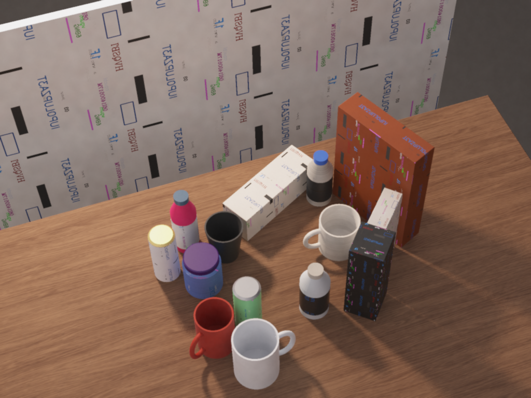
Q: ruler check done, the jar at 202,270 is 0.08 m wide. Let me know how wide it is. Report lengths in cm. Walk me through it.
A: Actual span ≈ 8.0 cm (your figure)
No estimate is needed, so the answer is 8.0 cm.
